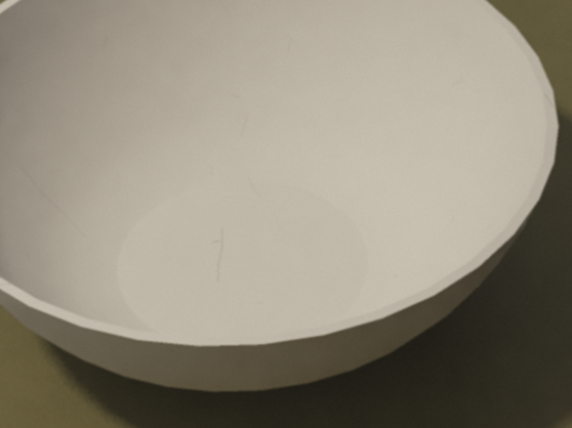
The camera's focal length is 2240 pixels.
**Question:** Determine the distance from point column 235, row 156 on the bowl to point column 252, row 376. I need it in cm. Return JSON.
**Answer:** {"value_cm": 13.1}

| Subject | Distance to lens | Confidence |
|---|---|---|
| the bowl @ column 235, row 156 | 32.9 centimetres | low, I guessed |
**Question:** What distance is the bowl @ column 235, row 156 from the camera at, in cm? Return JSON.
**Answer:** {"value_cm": 68.3}

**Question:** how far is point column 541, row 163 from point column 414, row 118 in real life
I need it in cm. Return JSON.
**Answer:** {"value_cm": 8}

